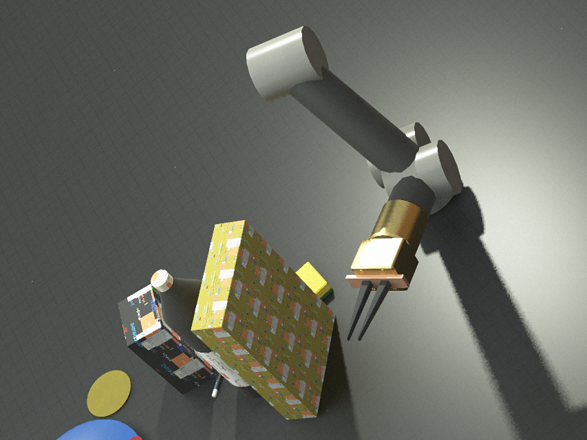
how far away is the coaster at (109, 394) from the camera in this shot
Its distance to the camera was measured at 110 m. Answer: About 3.04 m, going by the photo. Is 110 m a typo?
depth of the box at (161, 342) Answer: The depth is 2.85 m.
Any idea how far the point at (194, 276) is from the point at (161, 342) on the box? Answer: Approximately 0.27 m.
